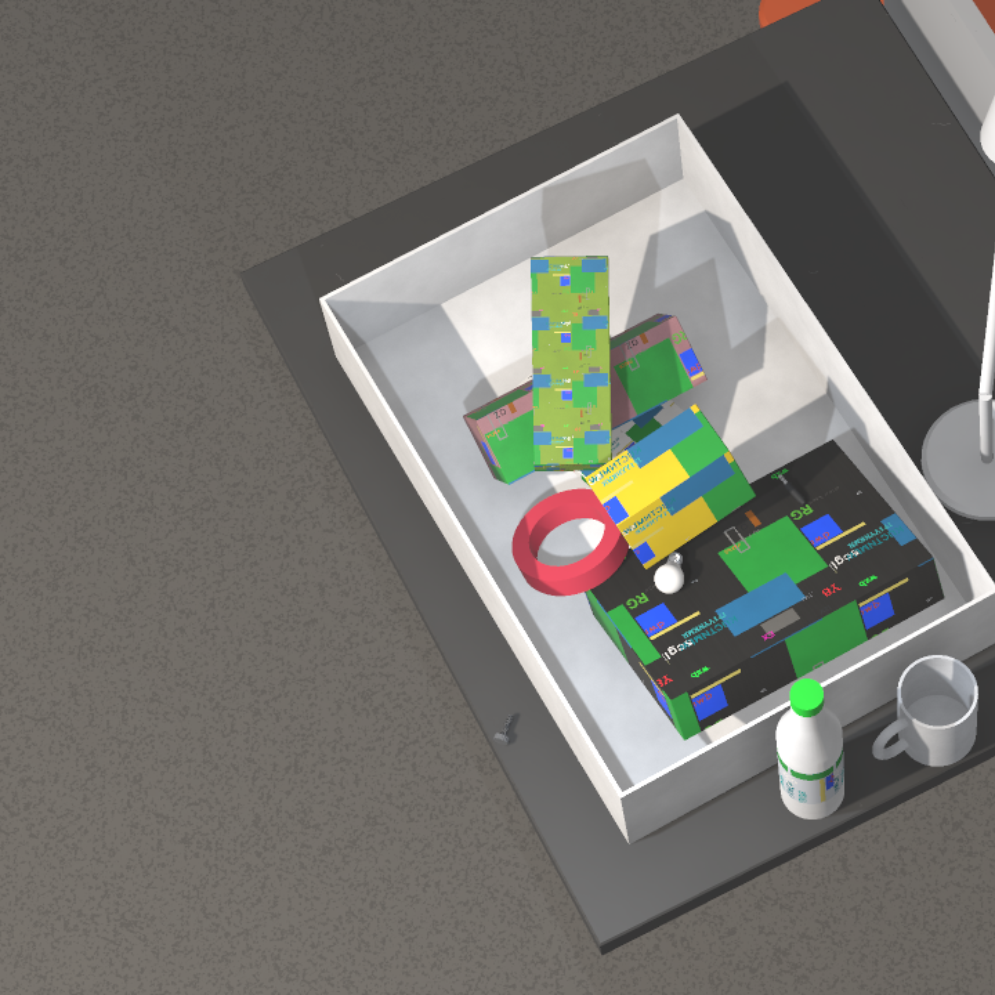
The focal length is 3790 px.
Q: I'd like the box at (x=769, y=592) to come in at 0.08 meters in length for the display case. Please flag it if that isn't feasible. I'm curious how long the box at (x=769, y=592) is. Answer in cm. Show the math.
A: Distance from the camera ≈ 353.1 cm
Endpoints: (628, 660), (896, 513)
Apparent span = √((896 − 628)² + (660 − 513)²) = 306 px
True span = distance from the camera × apparent span / focal length = 353.1 × 306 / 3790 = 28.5 cm
